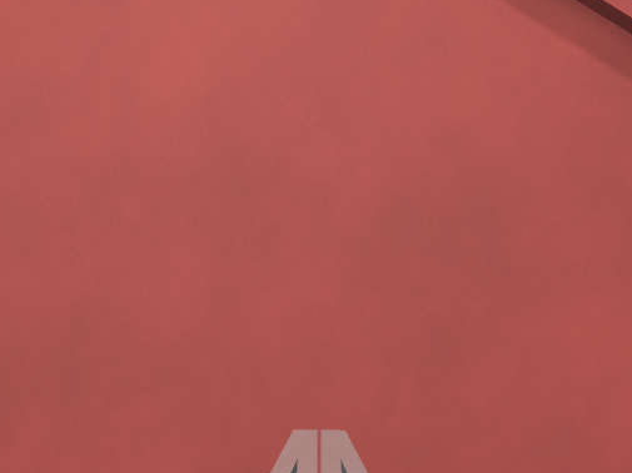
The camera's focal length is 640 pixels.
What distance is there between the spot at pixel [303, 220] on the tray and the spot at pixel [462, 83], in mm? about 58 millimetres
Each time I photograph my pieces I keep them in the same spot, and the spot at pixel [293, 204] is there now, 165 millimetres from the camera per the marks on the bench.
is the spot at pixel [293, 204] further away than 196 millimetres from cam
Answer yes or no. no
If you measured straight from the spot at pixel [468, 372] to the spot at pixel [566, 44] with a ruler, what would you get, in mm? about 87 millimetres
